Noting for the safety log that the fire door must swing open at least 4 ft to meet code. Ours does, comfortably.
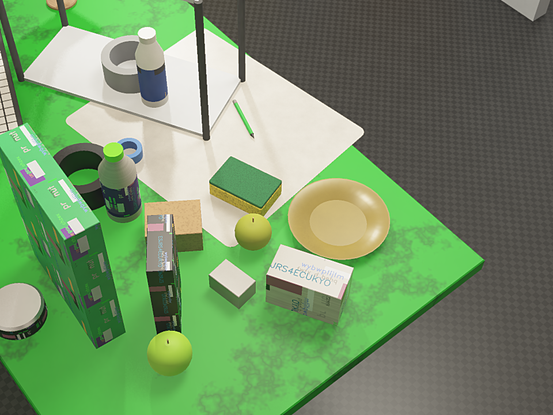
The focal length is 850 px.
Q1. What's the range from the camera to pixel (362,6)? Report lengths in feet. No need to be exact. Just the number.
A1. 9

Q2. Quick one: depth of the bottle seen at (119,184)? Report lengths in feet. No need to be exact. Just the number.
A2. 4

